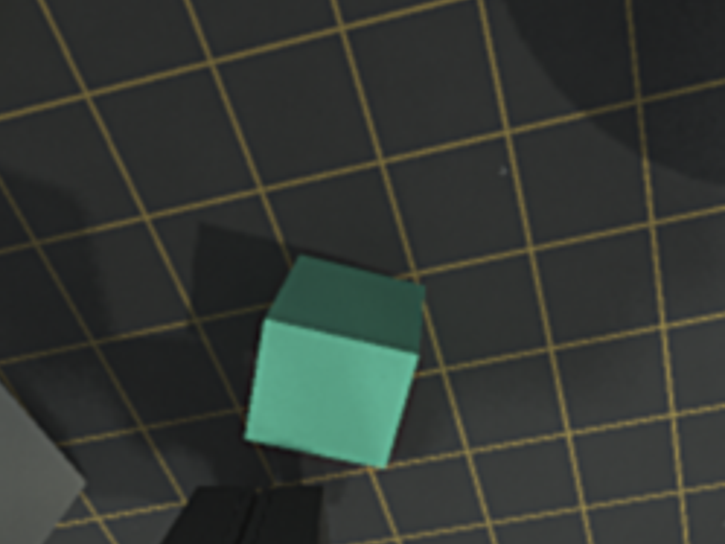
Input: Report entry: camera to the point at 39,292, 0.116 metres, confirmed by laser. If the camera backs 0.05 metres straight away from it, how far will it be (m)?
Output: 0.166
